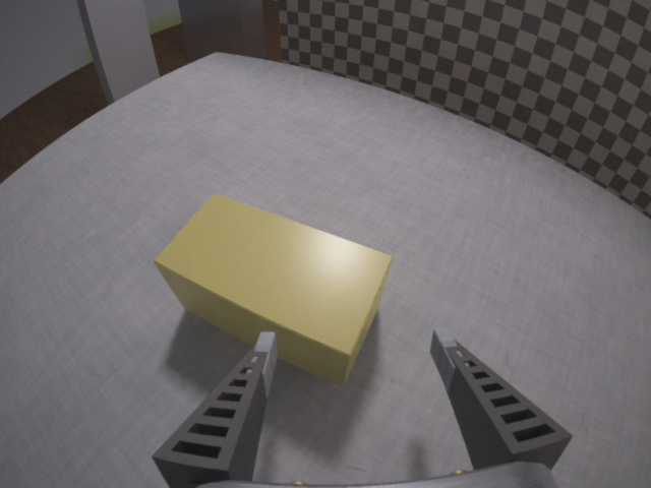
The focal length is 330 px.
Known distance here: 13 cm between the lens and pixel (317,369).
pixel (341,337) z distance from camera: 10.7 cm
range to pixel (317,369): 13 cm
